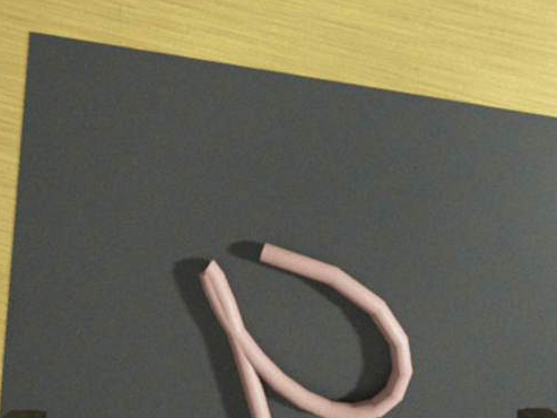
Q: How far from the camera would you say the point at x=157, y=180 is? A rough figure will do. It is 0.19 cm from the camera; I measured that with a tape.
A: I think there's been a mix-up: it looks like 0.19 metres, not 0.19 cm.
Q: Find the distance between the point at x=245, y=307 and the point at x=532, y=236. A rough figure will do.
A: About 0.1 metres
